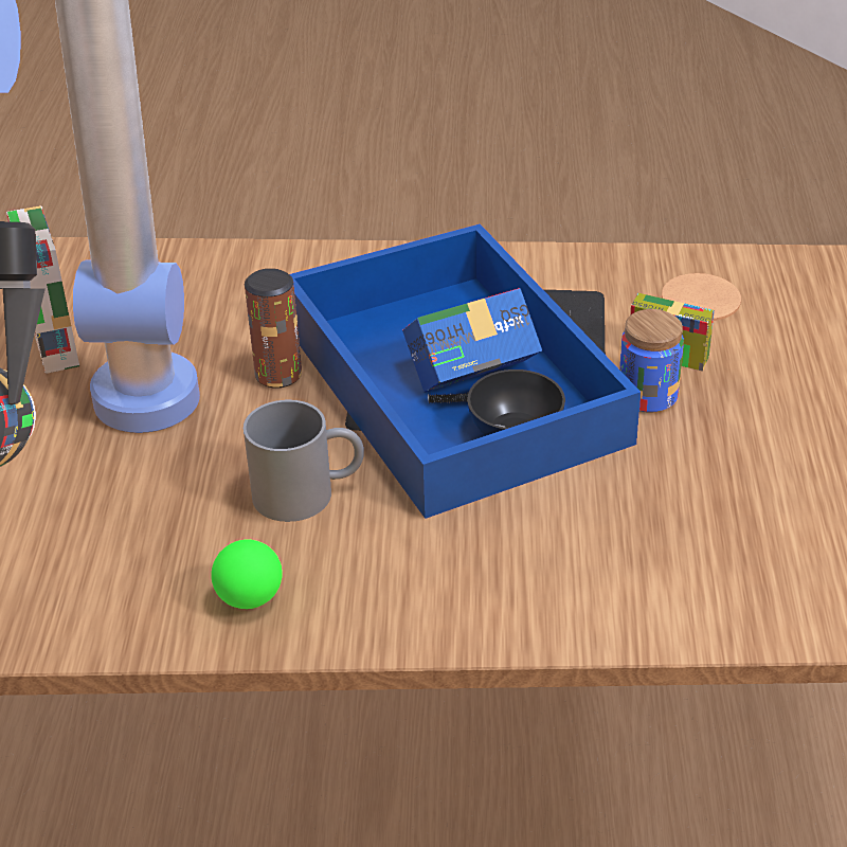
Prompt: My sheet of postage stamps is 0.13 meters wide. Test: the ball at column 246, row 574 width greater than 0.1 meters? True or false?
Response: False.

